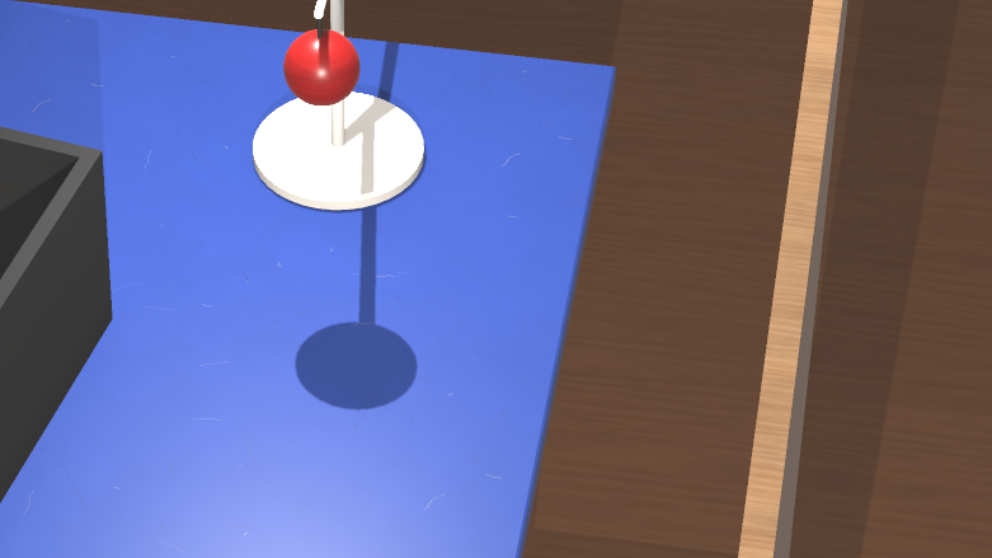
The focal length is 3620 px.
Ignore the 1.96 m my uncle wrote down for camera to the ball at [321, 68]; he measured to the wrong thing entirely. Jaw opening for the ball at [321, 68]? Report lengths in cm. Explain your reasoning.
Distance ≈ 264.6 cm
Edges: (283, 68), (360, 68)
Span in pixels = 360 - 283 = 77 px
Physical span = distance · span in pixels / focal length = 264.6 · 77 / 3620 = 5.6 cm
